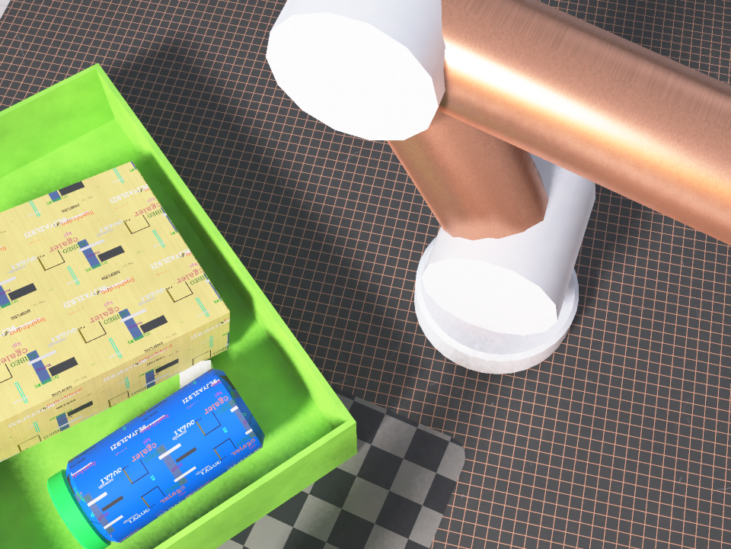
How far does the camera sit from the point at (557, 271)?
66.7 centimetres.
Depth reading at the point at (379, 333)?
80.1 centimetres.
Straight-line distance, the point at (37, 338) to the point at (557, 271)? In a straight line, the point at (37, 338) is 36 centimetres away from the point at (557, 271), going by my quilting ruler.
36 centimetres.
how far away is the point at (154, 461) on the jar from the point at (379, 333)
21.1 centimetres.
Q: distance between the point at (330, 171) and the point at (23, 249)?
26.9 centimetres.
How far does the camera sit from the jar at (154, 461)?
64.5 centimetres.
